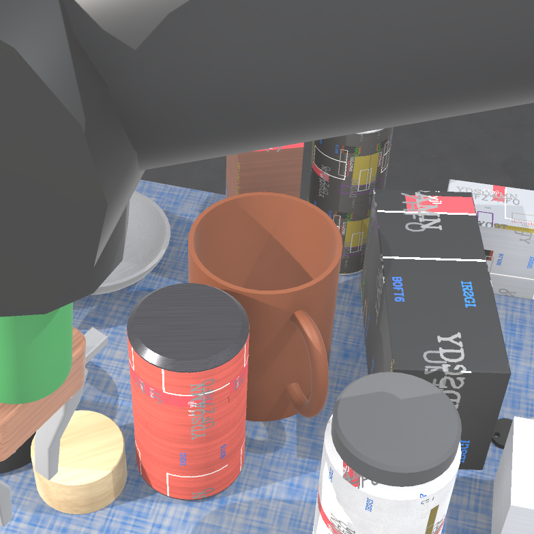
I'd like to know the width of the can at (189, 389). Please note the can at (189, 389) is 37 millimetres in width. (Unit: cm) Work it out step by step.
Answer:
Physical size = 3.7 cm (from the question)
So the width is 3.7 cm.
